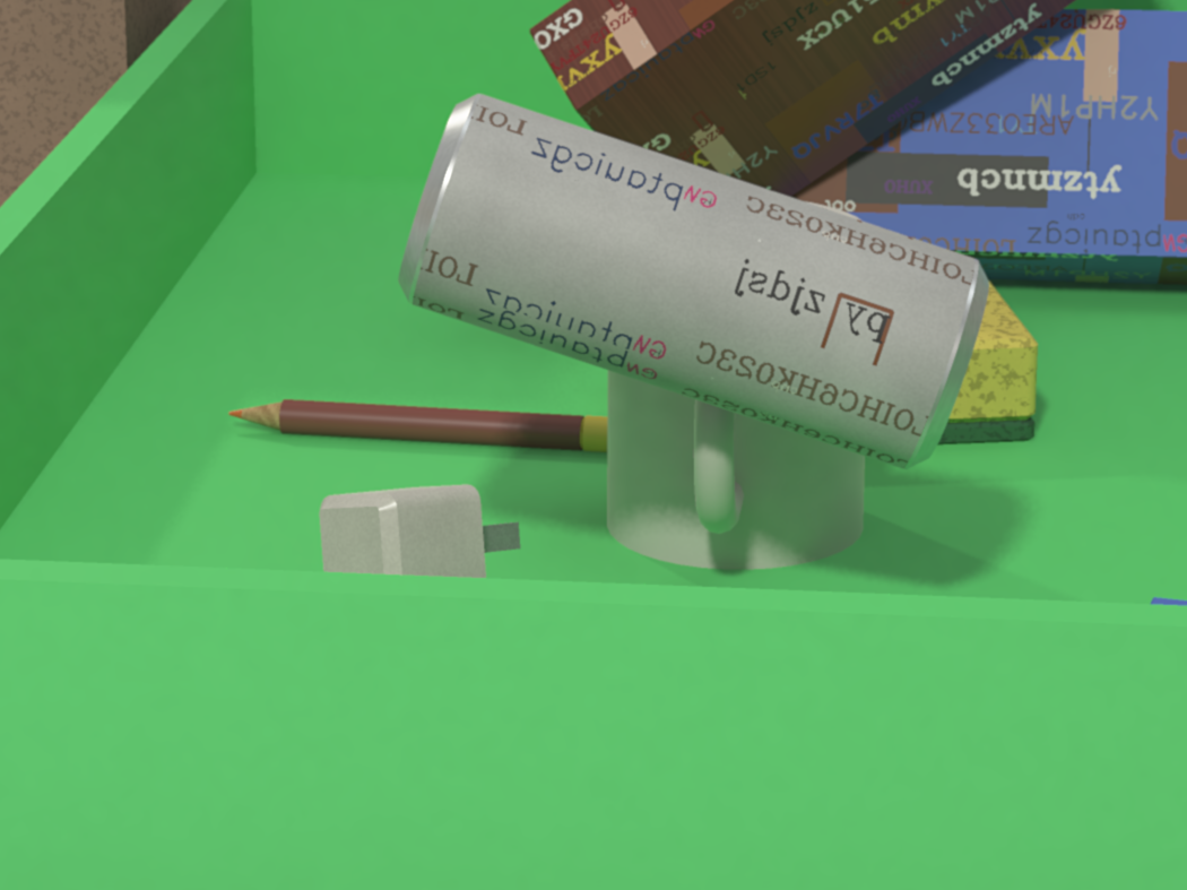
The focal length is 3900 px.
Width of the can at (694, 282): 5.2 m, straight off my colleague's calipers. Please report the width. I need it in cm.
About 5.2 cm, going by the photo. Is 5.2 m a typo?
